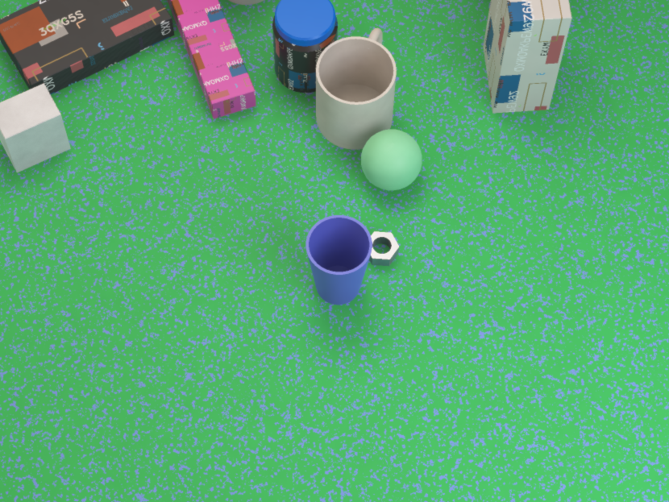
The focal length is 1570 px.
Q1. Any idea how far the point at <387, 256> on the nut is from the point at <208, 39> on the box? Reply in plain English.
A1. The 3D distance between the point at <387, 256> on the nut and the point at <208, 39> on the box comes to 0.33m.

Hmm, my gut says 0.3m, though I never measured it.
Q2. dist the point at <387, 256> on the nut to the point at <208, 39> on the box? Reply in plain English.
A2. The segment joining the point at <387, 256> on the nut and the point at <208, 39> on the box has a length of 0.33m.

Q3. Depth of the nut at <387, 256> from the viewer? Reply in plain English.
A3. The camera is separated from the nut at <387, 256> by 1.68m.

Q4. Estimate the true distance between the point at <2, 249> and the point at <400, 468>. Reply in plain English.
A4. In the real scene, the point at <2, 249> and the point at <400, 468> are separated by 0.49m, point to point.

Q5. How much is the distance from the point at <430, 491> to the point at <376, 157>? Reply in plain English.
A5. In the real scene, the point at <430, 491> and the point at <376, 157> are separated by 0.36m, point to point.

